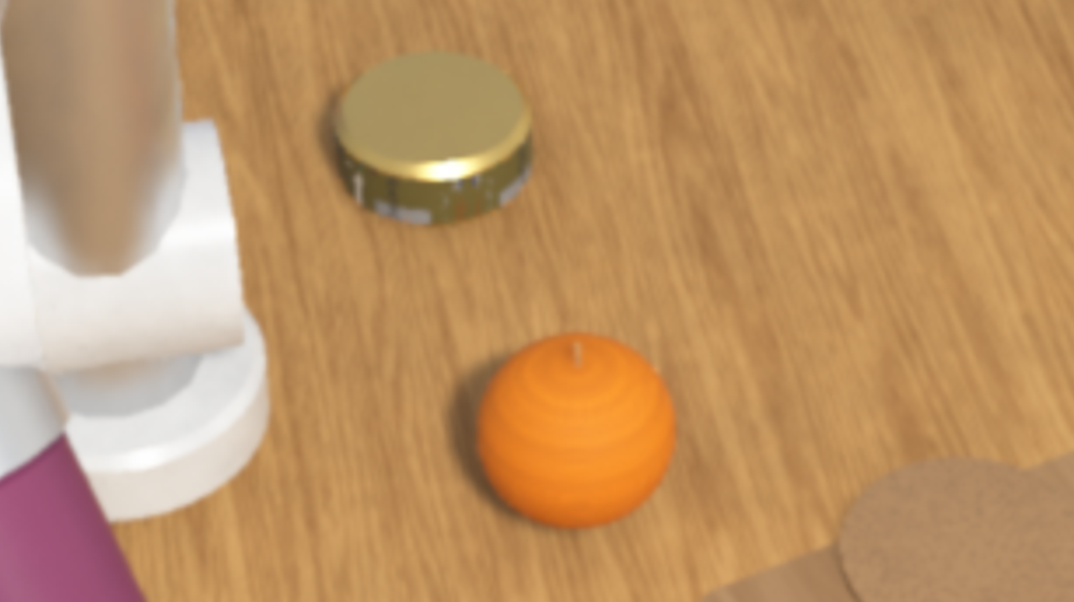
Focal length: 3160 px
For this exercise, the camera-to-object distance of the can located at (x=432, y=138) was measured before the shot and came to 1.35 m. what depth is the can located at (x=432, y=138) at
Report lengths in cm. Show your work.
Depth = 135.0 cm (from the question)
No estimate is needed, so the answer is 135.0 cm.
